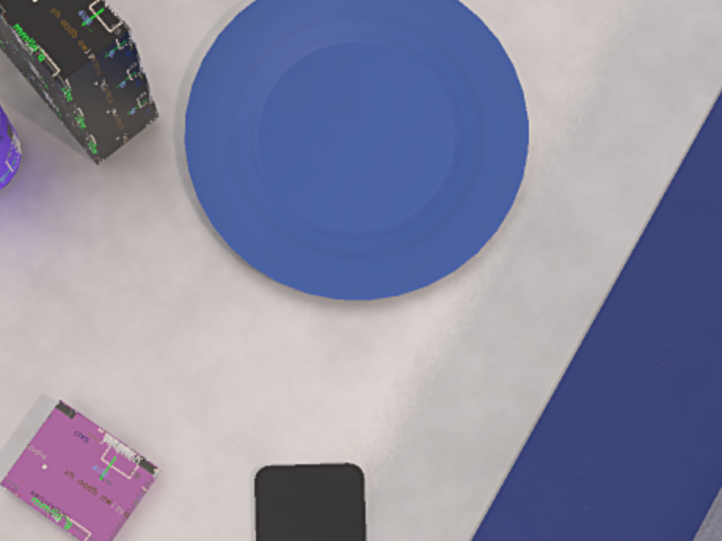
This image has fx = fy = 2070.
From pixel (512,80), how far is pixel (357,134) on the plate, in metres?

~0.12 m

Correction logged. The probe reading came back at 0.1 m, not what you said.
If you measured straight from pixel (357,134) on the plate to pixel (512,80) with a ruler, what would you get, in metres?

0.1 m

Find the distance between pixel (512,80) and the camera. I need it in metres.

~1.26 m

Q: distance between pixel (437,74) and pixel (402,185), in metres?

~0.07 m

